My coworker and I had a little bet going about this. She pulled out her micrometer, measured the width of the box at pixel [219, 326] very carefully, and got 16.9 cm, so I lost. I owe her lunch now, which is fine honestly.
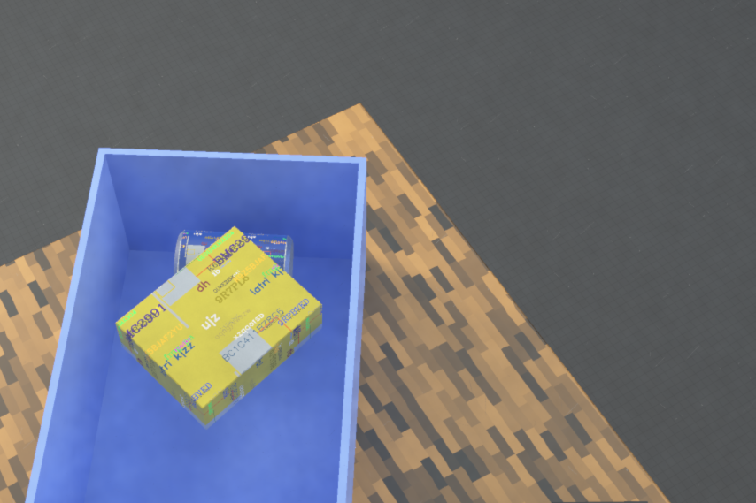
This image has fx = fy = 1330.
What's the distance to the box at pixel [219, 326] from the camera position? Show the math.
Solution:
True size = 16.9 cm (given)
Opposite edges: (157, 379), (282, 269)
Size in pixels = √((282 - 157)² + (379 - 269)²) = 167 px
Depth = focal length · true size / size in pixels = 1330 · 16.9 / 167 = 134.6 cm
